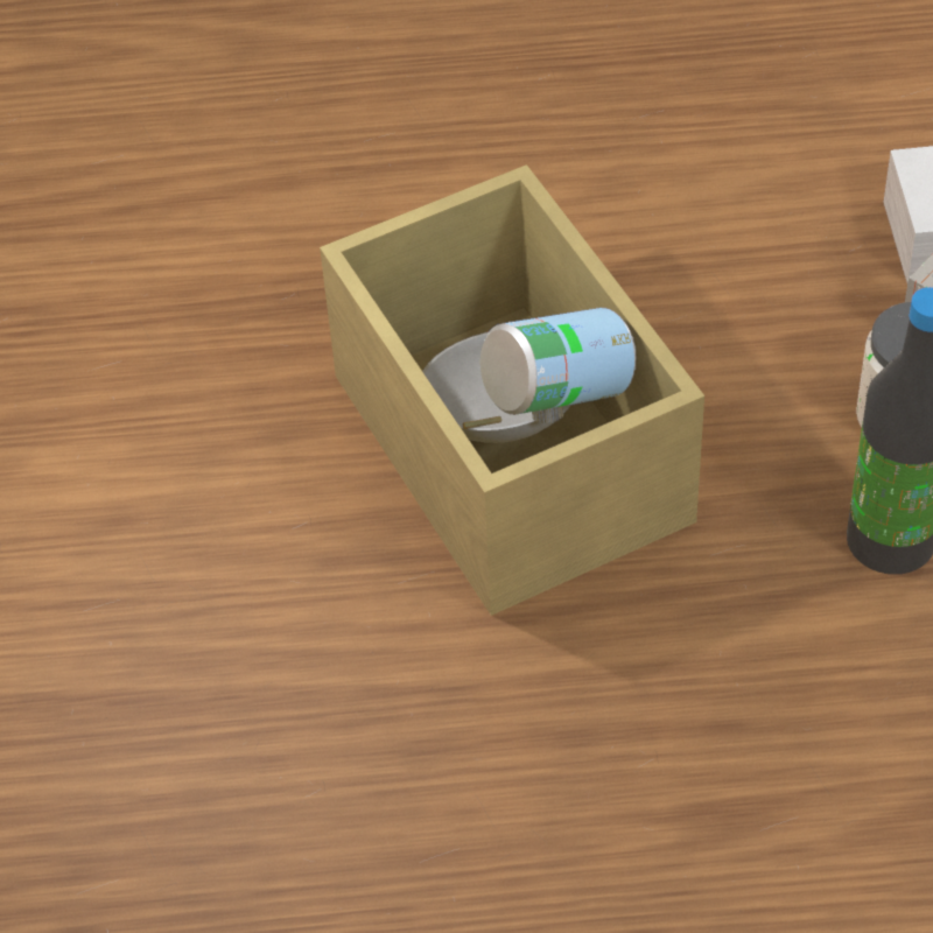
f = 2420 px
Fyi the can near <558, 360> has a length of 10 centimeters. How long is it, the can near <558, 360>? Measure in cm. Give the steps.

True span: about 10.0 cm, as given
So the length is 10.0 cm.
